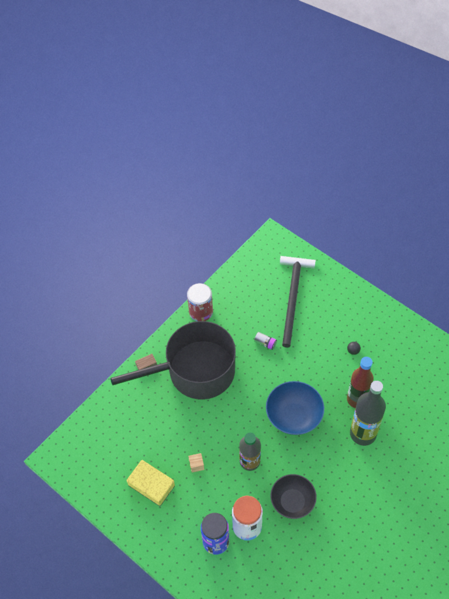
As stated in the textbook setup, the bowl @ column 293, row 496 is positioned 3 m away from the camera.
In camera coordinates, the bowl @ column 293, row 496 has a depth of 3 m.
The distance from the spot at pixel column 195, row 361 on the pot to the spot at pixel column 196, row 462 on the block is 0.4 m.
